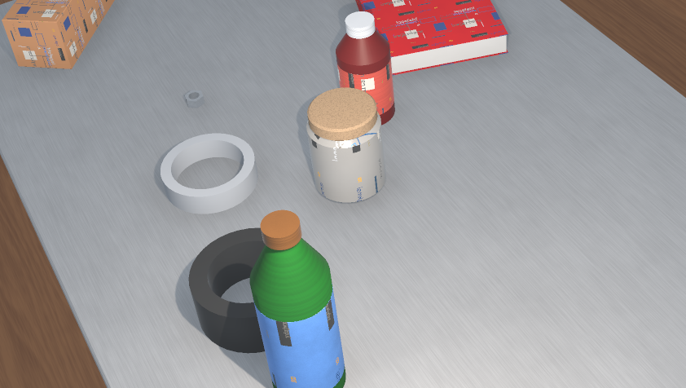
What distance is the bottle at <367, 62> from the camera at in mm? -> 1157 mm
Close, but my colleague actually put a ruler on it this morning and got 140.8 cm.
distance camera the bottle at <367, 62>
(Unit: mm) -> 1408 mm
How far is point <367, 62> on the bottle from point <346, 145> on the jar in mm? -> 150 mm
